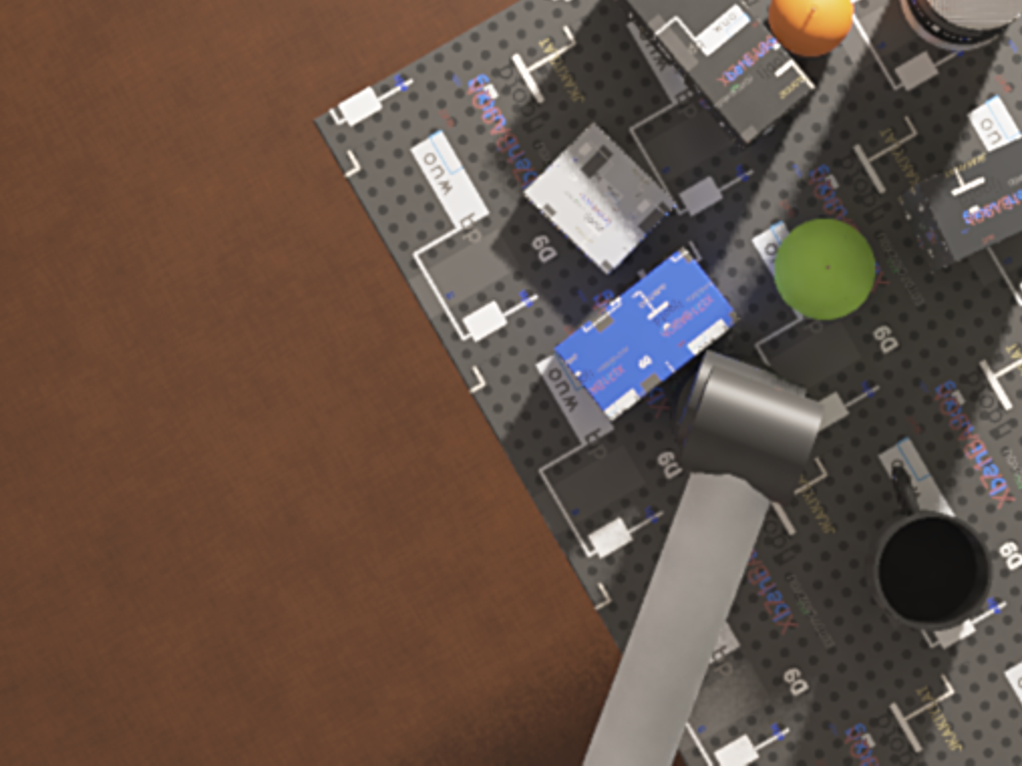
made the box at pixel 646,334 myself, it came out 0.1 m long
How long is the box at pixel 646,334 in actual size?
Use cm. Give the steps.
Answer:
True size = 10.0 cm (as stated)
There's nothing to calculate: the length is 10.0 cm.
